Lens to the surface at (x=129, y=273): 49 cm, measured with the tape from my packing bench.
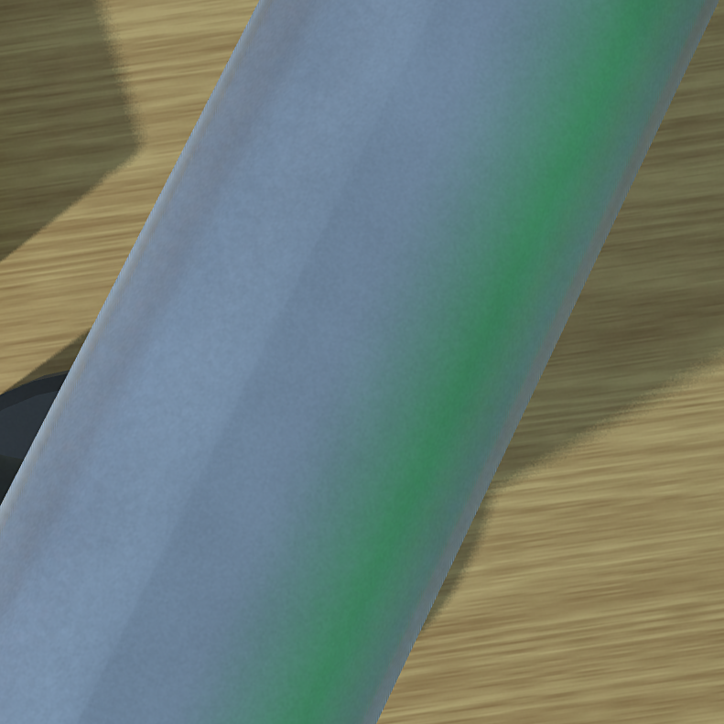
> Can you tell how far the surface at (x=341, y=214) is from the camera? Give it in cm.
About 46.8 cm.
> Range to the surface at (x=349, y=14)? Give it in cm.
About 48 cm.
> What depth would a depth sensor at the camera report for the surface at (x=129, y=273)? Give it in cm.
49 cm.
